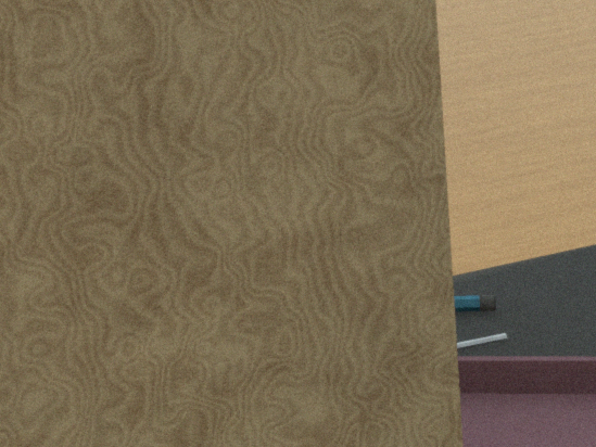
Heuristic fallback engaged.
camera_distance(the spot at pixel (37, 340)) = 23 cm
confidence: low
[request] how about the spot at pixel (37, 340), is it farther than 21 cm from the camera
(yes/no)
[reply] yes
